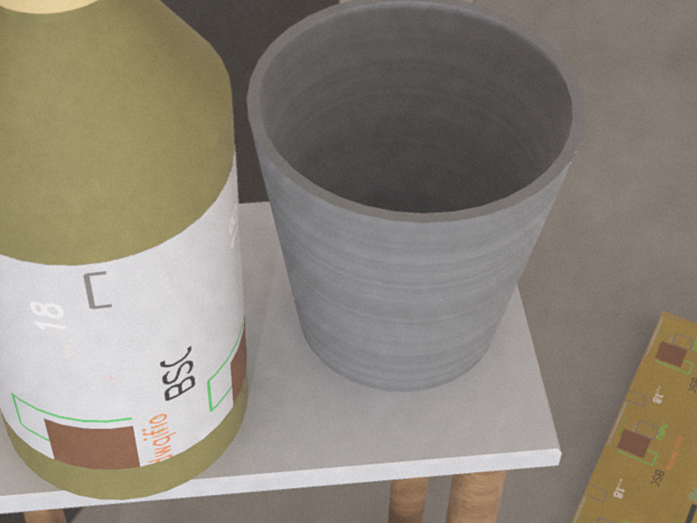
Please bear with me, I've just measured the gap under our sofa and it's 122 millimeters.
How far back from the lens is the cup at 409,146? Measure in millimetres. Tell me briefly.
382 millimeters from the camera.
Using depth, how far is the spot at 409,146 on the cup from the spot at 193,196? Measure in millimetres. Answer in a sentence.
My estimate is 117 millimeters.
